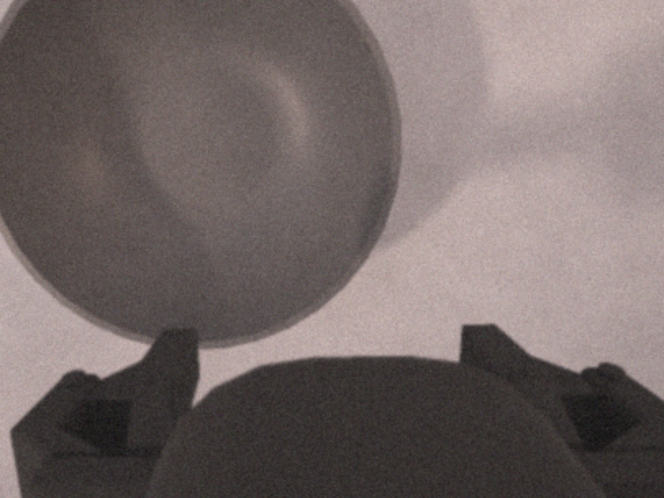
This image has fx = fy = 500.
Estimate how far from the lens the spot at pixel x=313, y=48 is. Approximately 7 inches
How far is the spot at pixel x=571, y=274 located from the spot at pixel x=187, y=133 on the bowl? Approximately 7 inches
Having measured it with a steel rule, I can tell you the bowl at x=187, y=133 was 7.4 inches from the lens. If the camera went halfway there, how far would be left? 3.7 inches
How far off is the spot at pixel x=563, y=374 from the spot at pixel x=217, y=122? Approximately 5.6 inches
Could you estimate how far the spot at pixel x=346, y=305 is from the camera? Approximately 8.6 inches
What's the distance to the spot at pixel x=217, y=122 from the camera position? Approximately 7.4 inches
